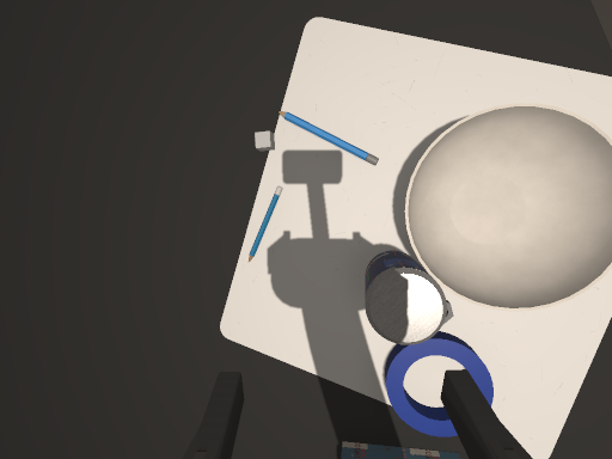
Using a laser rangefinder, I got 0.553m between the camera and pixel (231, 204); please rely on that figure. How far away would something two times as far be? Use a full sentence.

That comes to 1.106m.

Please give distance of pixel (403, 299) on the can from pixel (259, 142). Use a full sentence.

Taking depth into account, pixel (403, 299) on the can and pixel (259, 142) are 0.332m apart.

